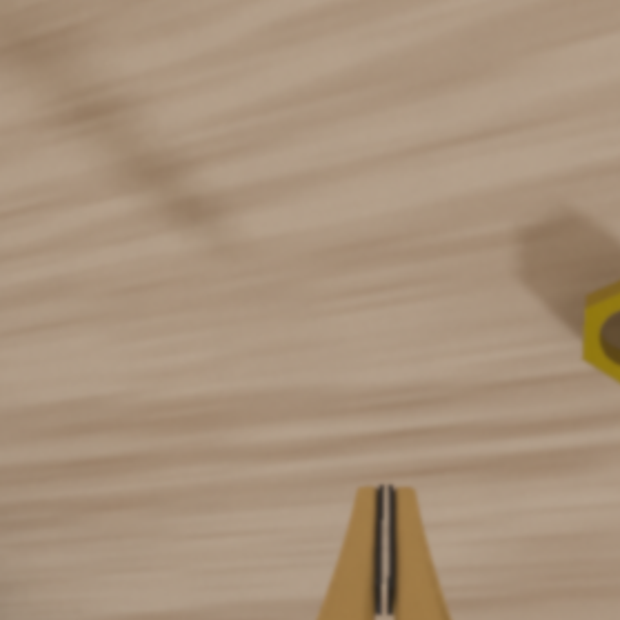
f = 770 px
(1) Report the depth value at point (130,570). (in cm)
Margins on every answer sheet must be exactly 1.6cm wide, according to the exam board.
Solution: ~19.4cm
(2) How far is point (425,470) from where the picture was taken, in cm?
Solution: ~15.8cm
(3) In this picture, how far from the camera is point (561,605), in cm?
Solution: ~15.7cm
